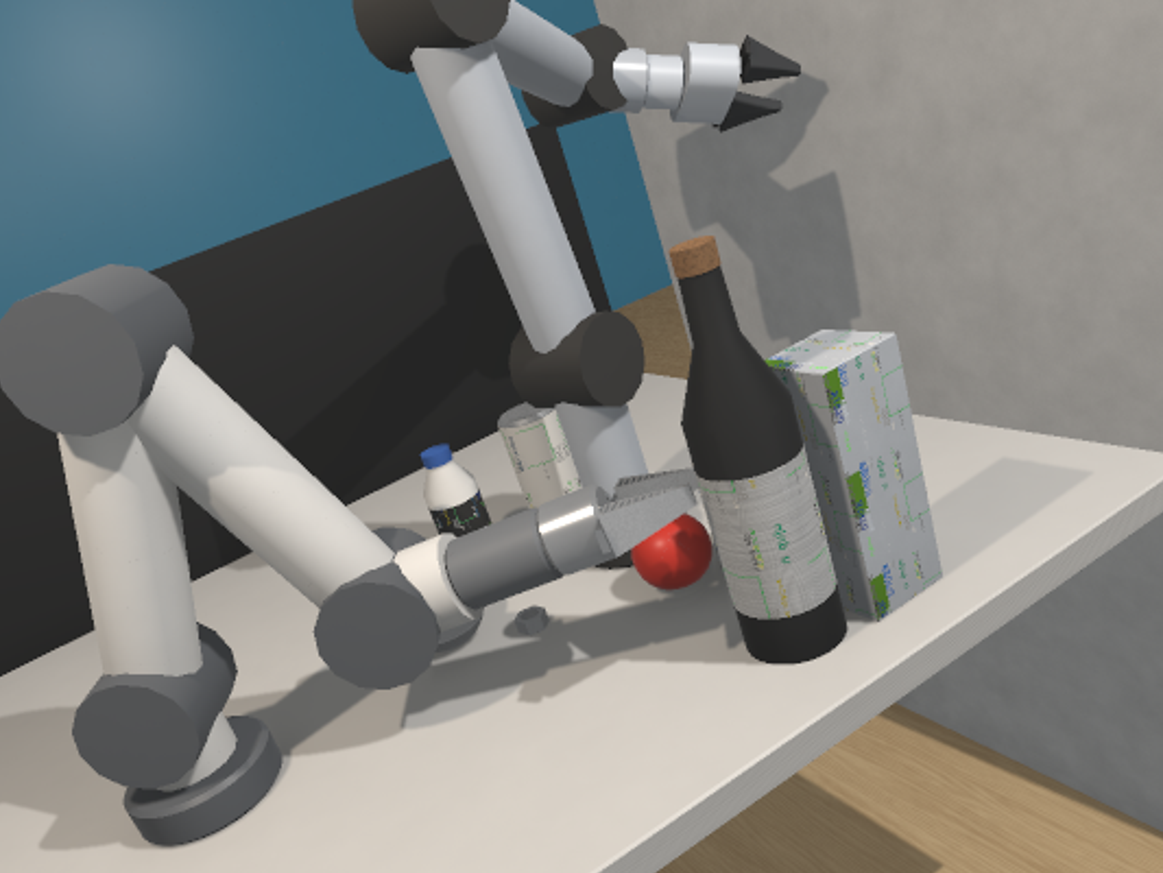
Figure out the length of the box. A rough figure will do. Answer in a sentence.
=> My estimate is 21 cm.
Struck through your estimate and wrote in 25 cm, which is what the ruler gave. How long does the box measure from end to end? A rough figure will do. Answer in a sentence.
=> It's 25 cm long.
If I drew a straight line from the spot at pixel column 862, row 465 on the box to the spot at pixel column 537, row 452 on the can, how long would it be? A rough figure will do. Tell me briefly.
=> Straight line: 52 cm.
